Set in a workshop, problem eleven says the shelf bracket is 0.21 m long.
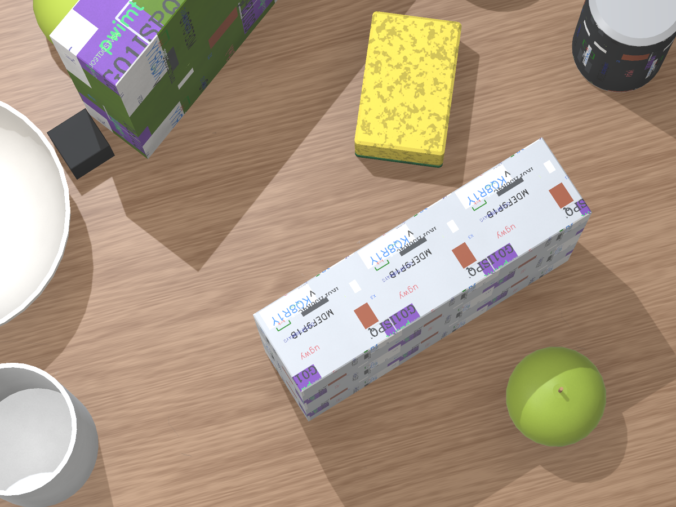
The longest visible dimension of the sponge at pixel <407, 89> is 0.1 m.
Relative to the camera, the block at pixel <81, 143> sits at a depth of 1.45 m.
